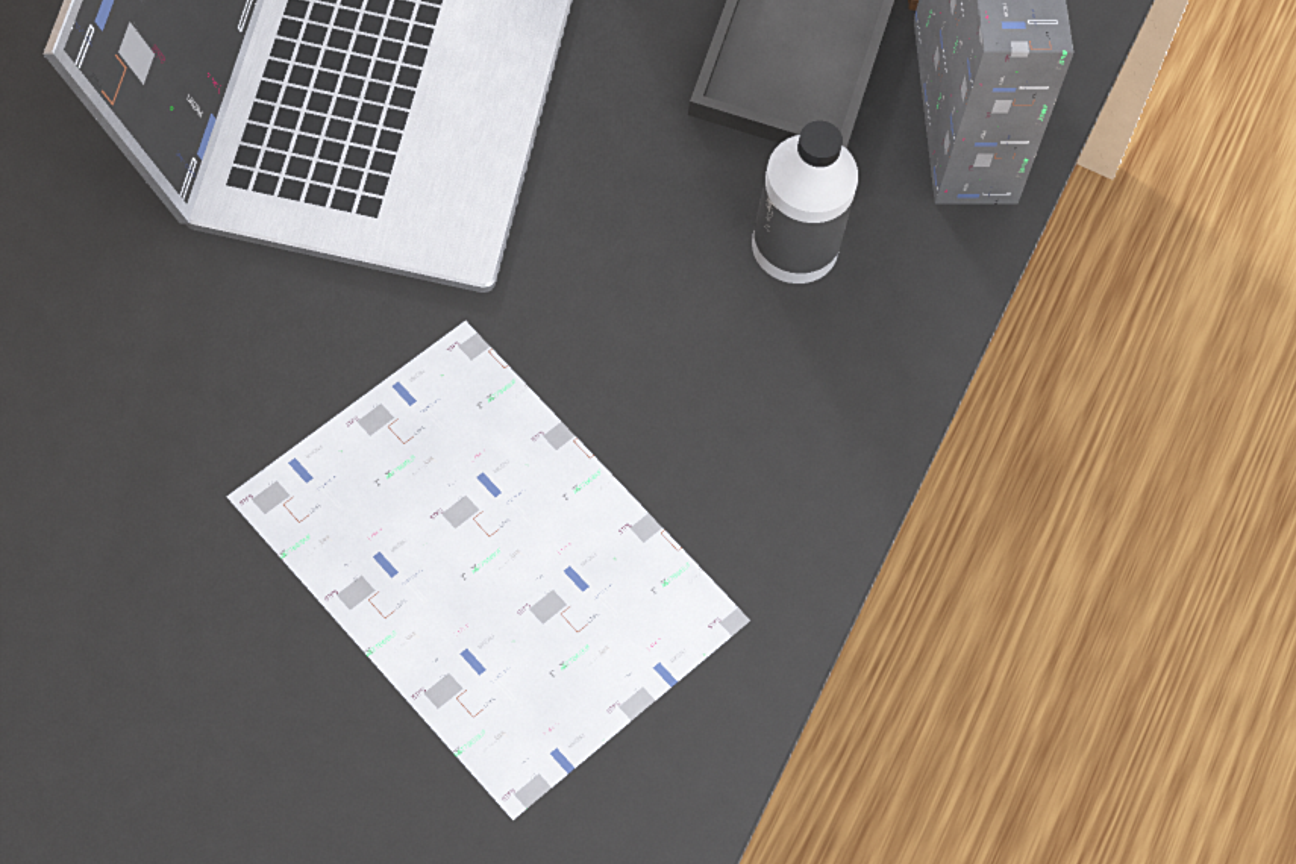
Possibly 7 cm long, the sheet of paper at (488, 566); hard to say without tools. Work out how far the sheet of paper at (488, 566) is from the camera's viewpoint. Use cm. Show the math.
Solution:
Actual size ≈ 29.3 cm
Endpoints: (352, 405), (630, 719)
Apparent size = √((630 - 352)² + (719 - 405)²) = 419 px
Focal length ≈ 2870 px
Distance = focal length × actual size / apparent size = 2870 × 29.3 / 419 = 200.7 cm
